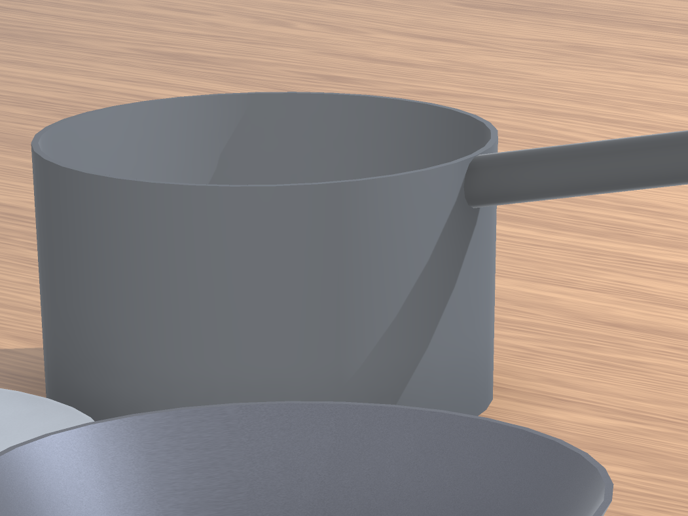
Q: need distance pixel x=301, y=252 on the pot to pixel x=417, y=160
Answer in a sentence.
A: Measured point to point, pixel x=301, y=252 on the pot and pixel x=417, y=160 are 0.17 m apart.
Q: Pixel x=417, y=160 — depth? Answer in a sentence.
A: The depth of pixel x=417, y=160 is 1.85 m.
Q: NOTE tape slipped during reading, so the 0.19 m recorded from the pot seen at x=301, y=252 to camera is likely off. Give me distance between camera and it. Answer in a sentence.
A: Along the camera's viewing axis, the pot seen at x=301, y=252 is 1.68 m out.
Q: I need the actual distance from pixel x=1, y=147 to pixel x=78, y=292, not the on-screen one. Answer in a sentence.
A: Going straight from pixel x=1, y=147 to pixel x=78, y=292 covers 0.61 m.
